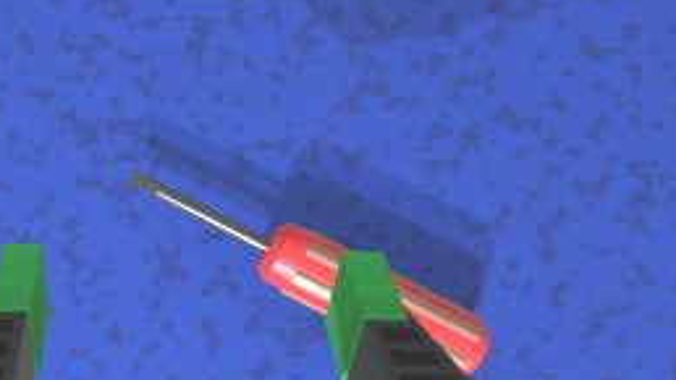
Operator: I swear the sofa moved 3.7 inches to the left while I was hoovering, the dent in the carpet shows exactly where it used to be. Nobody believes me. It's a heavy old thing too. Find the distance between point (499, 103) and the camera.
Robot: 10.7 inches
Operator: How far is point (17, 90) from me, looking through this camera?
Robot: 8.8 inches
